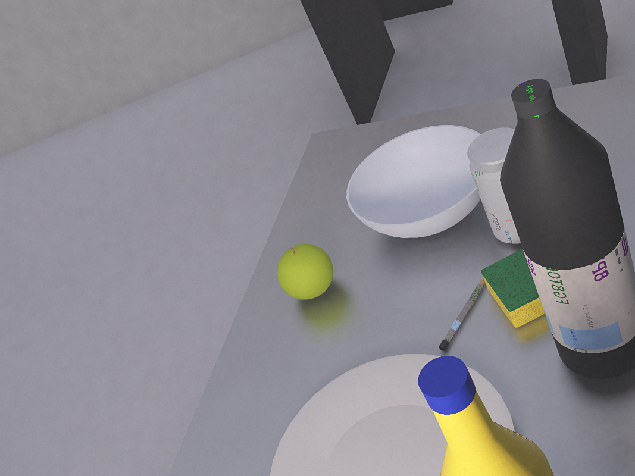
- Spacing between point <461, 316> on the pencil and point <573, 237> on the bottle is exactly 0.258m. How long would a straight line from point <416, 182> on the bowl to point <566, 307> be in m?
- around 0.414m
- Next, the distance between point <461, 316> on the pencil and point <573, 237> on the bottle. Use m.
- 0.258m
